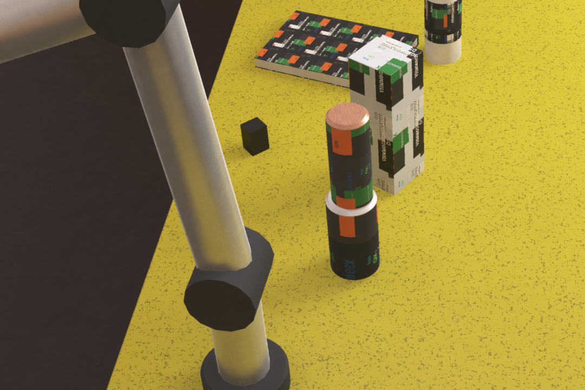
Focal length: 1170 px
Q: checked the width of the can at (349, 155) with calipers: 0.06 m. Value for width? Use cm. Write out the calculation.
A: Real size = 6.0 cm (given)
No estimate is needed, so the answer is 6.0 cm.
